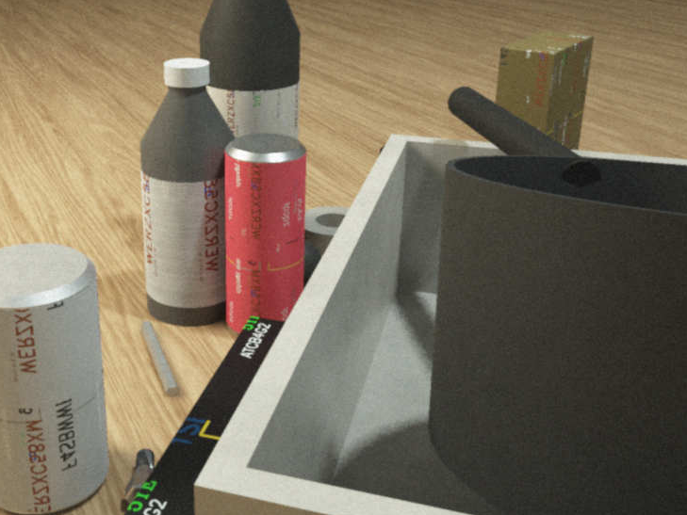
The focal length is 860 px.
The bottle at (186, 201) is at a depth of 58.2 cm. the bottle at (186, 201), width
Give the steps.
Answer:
Depth: about 58.2 cm (as stated)
Endpoints: (141, 190), (224, 194)
Apparent size = sqrt((224 - 141)^2 + (194 - 190)^2) = 83 px
Actual size = depth * apparent size / focal length = 58.2 * 83 / 860 = 5.6 cm
